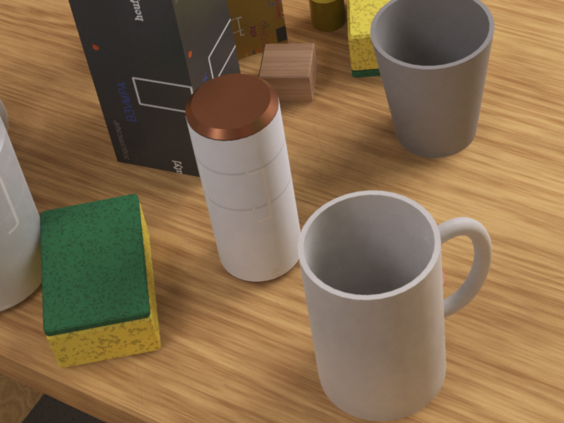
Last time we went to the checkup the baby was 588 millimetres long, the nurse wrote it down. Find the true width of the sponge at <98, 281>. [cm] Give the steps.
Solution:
Depth ≈ 78.7 cm
Opposite edges: (42, 286), (153, 275)
Apparent span = √((153 - 42)² + (286 - 275)²) = 112 px
Focal length ≈ 1300 px
Real span = depth · apparent span / focal length = 78.7 · 112 / 1300 = 6.8 cm
